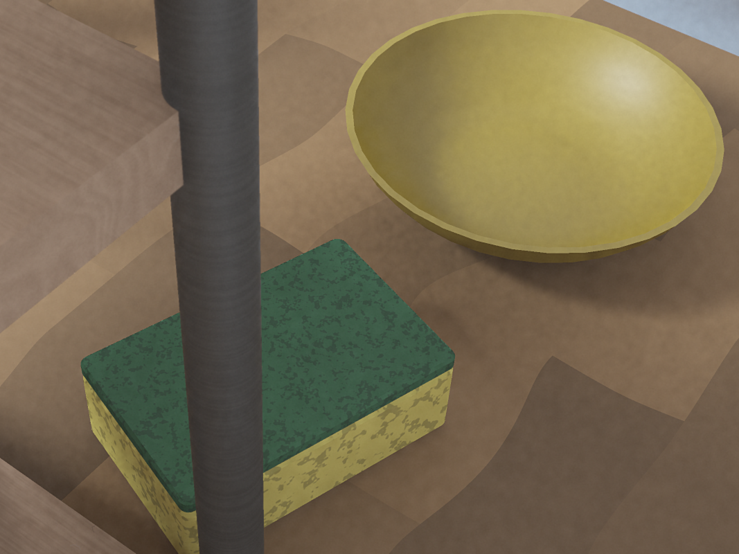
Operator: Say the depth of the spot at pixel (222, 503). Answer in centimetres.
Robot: The spot at pixel (222, 503) is at a depth of 31.5 centimeters.
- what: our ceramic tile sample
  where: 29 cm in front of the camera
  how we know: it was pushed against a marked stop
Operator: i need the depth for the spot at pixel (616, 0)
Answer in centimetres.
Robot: In camera coordinates, the spot at pixel (616, 0) has a depth of 69 centimeters.
